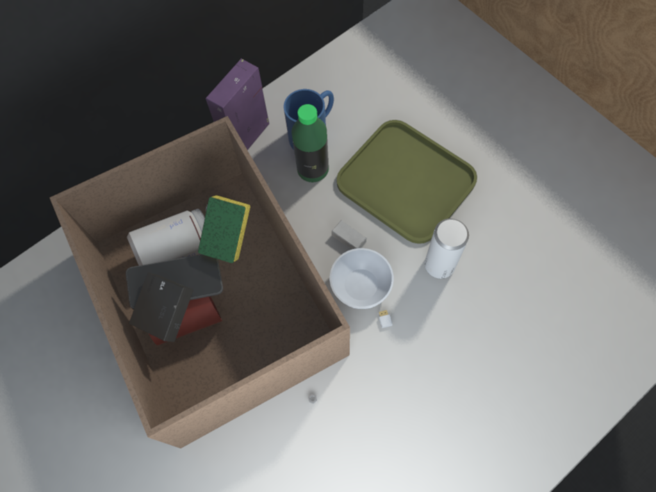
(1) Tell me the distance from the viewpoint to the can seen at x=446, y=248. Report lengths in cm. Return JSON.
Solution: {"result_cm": 91.6}
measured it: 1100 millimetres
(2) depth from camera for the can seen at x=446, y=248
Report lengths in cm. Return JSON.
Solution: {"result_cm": 110}
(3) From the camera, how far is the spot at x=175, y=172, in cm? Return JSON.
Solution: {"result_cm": 122.2}
